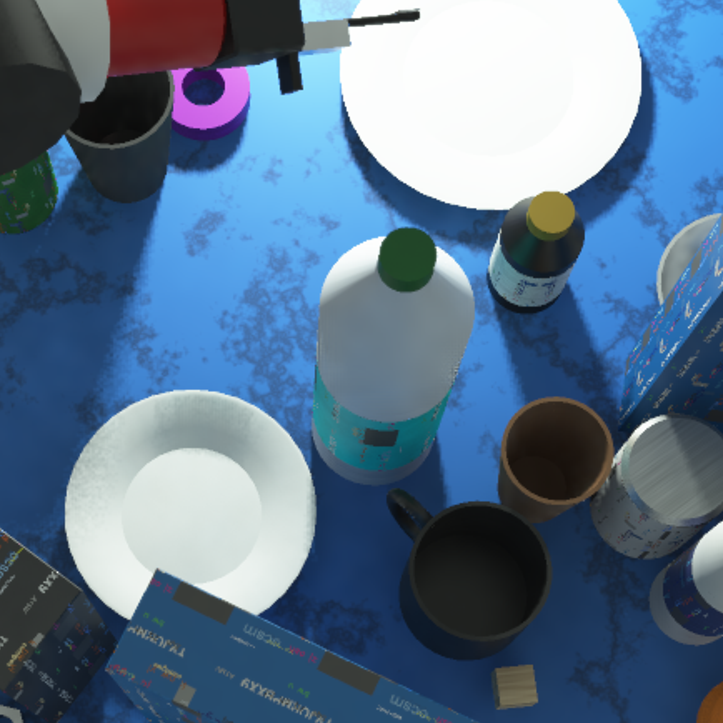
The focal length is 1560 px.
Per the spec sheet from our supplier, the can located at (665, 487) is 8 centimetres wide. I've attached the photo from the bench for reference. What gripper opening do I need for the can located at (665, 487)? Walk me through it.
Actual size ~ 8.0 cm (from the question)
No estimate is needed, so the answer is 8.0 cm.
